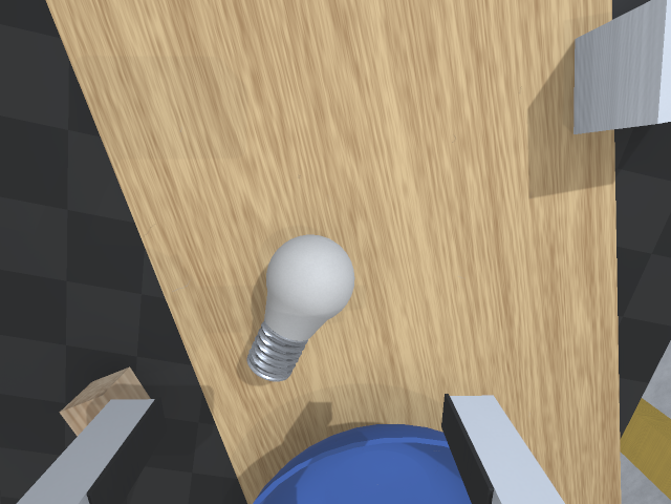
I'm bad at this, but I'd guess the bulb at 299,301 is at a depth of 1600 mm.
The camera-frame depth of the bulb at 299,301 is 144 mm.
